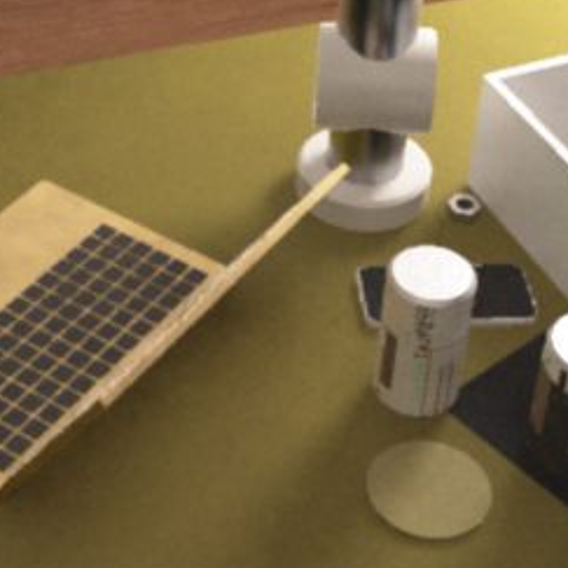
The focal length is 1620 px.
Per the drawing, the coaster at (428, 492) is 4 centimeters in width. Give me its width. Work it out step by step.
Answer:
True size ≈ 4.0 cm (from the question)
There's nothing to calculate: the width is 4.0 cm.
